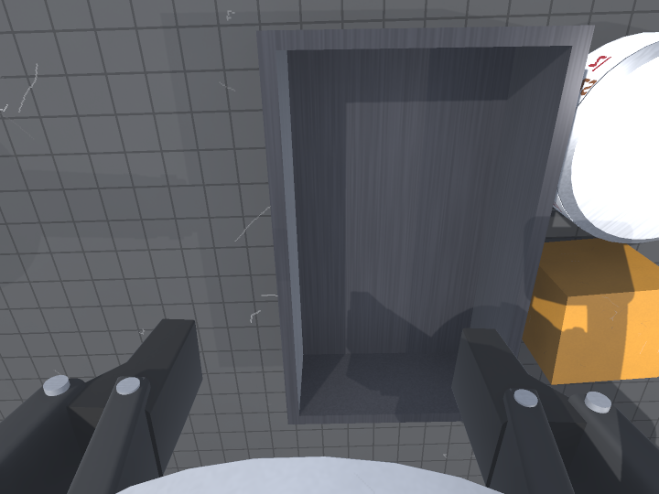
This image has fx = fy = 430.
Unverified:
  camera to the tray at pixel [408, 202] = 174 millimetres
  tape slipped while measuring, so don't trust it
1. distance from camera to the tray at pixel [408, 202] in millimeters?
213
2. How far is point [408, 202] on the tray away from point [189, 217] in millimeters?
111
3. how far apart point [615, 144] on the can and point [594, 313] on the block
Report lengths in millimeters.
72
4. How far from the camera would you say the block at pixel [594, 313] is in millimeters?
186
